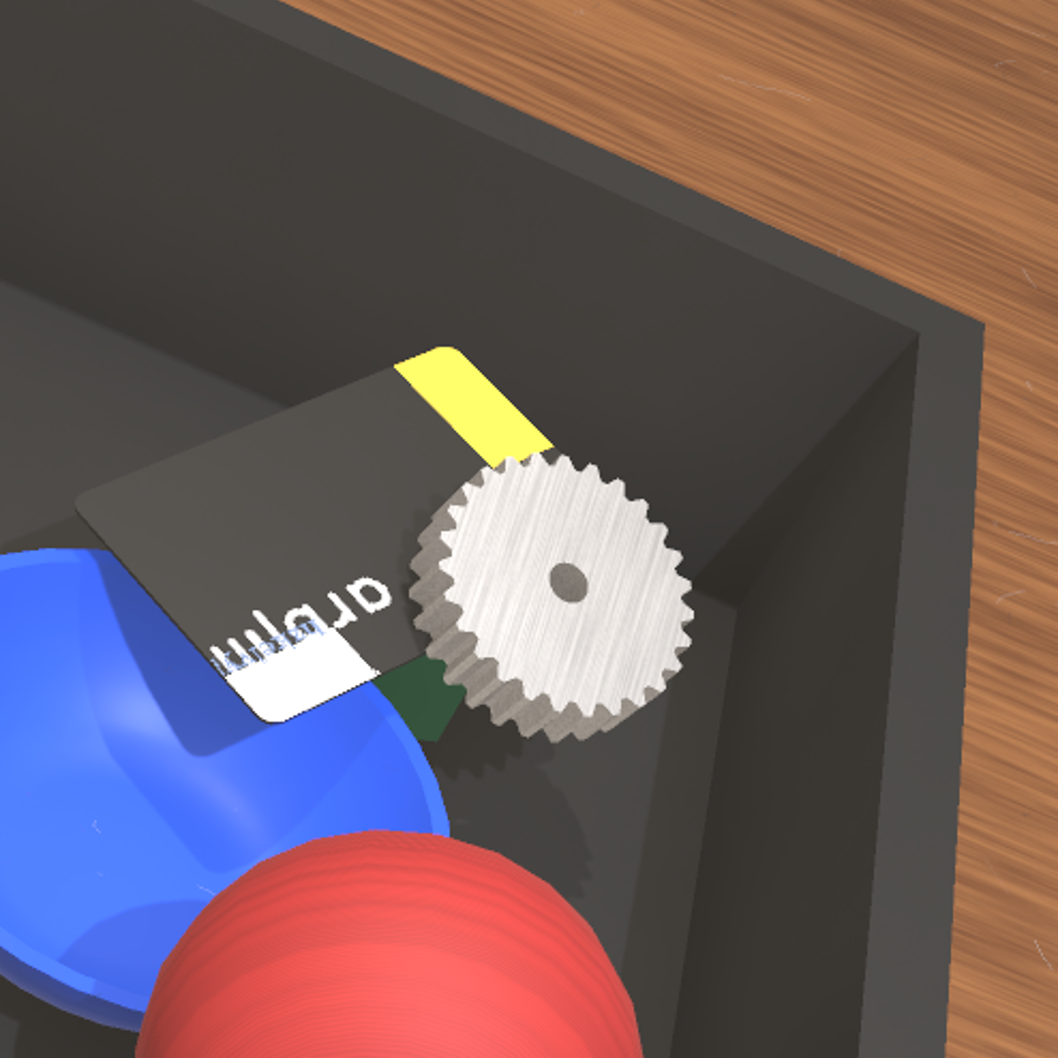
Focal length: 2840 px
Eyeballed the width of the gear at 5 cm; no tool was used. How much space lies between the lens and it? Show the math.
Physical size ≈ 4.6 cm
Edges: (451, 497), (652, 698)
Size in the image = sqrt((652 - 451)^2 + (698 - 497)^2) = 284 px
Depth = focal length * physical size / size in the image = 2840 * 4.6 / 284 = 46.0 cm
